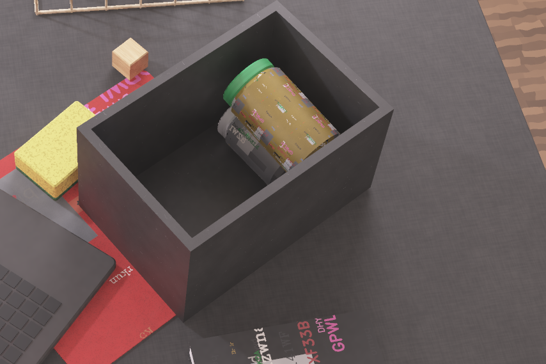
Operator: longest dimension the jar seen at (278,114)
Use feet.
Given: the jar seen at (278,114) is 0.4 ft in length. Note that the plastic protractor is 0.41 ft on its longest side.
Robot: You said it's 0.4 ft.
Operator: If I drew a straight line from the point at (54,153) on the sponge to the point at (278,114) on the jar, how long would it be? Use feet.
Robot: I get 0.9 ft.
